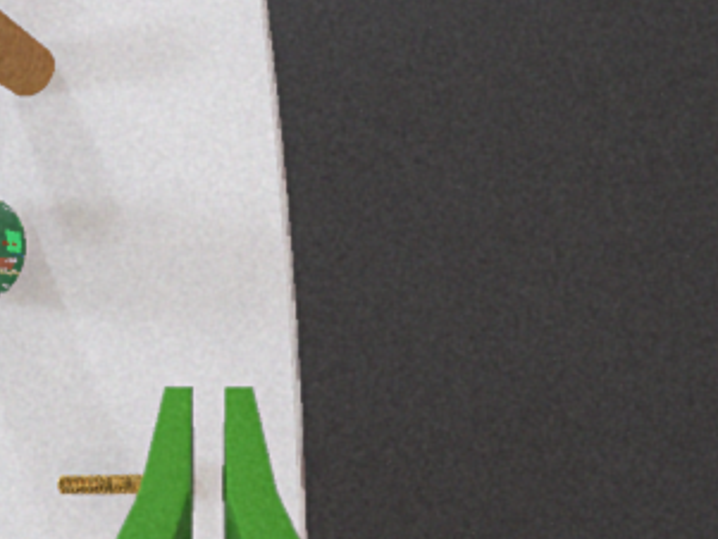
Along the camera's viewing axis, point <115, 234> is 11.8 in out.
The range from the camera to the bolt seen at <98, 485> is 10.9 in.
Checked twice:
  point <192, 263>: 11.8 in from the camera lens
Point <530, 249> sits 39.7 in from the camera.
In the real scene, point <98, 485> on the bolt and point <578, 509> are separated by 38 in, point to point.
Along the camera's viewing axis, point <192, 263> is 11.8 in out.
